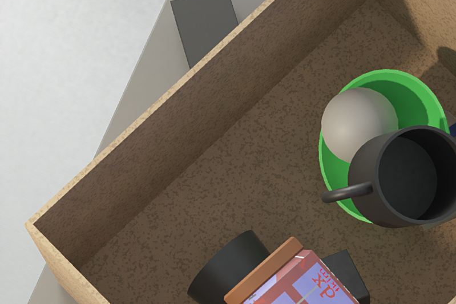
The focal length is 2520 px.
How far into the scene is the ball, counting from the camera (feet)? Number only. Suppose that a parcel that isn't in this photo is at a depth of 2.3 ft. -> 7.3
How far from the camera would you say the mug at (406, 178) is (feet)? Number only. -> 7.2
